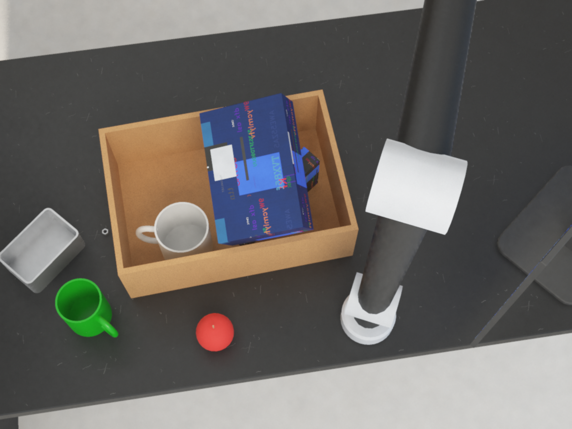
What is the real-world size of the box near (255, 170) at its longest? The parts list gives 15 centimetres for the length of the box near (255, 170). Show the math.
Real size = 15.0 cm (as stated)
Answer: 15.0 cm
